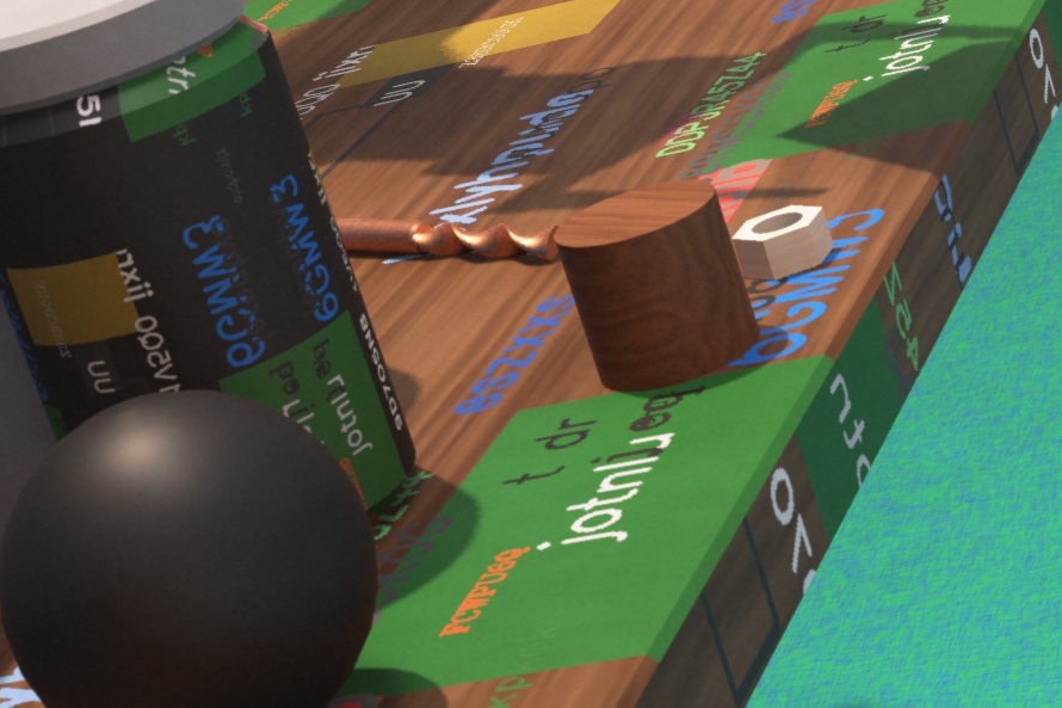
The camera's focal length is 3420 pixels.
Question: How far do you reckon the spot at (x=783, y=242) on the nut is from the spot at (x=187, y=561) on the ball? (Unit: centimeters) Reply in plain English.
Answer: Estimated: 23.5 centimeters.

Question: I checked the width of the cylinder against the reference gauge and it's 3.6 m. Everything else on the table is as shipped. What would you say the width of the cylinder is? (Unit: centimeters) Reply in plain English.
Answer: That 3.6 m doesn't fit this picture. I'd estimate 3.6 centimeters.

